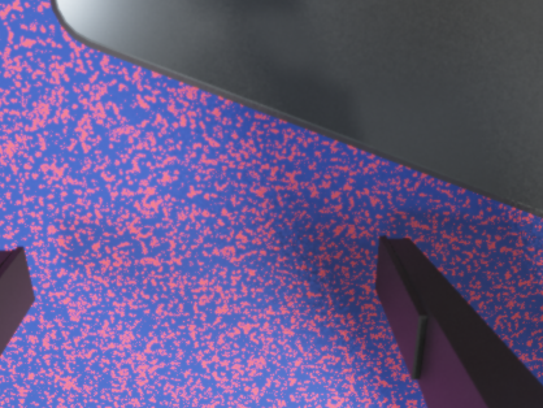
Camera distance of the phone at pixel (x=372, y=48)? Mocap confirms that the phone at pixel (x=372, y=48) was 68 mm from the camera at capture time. 68 mm
